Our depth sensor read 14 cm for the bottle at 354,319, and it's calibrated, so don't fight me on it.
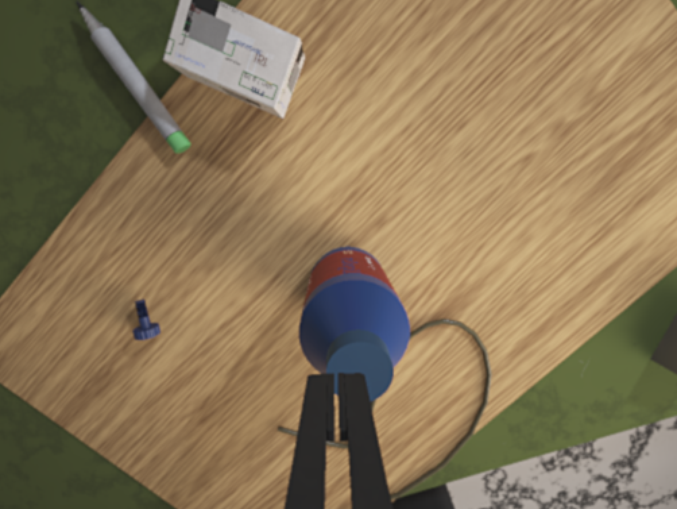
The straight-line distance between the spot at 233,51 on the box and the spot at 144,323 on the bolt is 16.8 cm.
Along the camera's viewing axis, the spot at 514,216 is 22.6 cm out.
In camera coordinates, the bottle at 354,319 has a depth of 14 cm.
